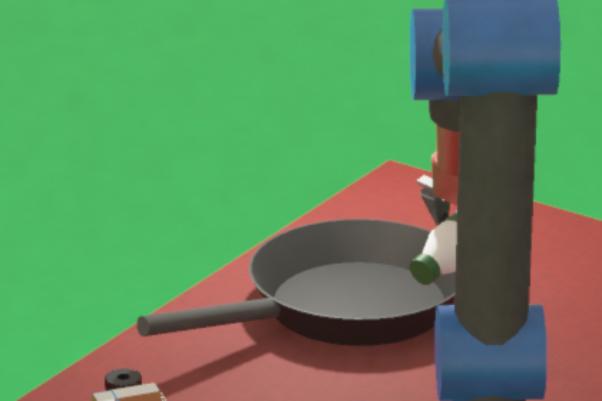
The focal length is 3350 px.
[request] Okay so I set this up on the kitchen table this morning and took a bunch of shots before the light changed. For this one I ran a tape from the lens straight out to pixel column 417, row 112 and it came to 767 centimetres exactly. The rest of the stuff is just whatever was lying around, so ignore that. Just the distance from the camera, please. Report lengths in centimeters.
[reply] 767 centimetres
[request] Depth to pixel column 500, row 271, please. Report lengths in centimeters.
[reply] 380 centimetres
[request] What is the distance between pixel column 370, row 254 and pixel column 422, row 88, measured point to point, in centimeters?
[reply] 61 centimetres
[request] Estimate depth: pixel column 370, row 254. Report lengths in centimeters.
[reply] 460 centimetres
